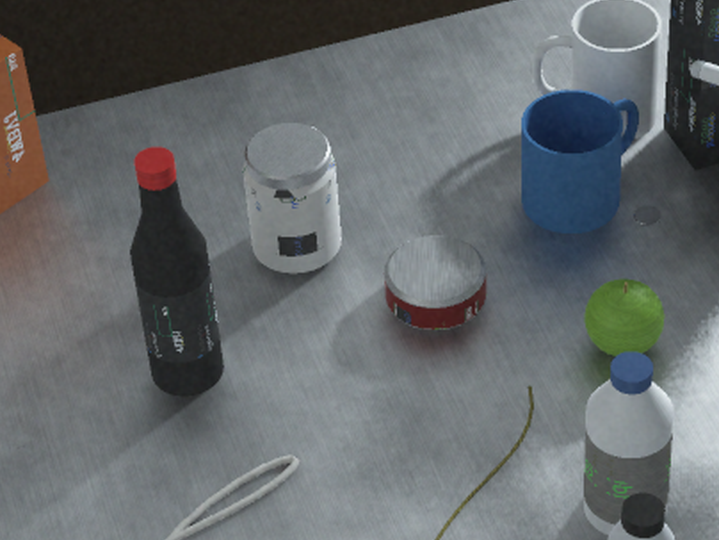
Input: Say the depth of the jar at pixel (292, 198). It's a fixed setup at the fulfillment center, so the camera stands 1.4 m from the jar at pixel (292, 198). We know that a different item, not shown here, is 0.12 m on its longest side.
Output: 1.4 m.
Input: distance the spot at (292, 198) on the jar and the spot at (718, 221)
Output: 0.3 m.
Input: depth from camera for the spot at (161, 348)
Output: 1.4 m.
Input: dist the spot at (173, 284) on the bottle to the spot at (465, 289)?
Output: 0.2 m.
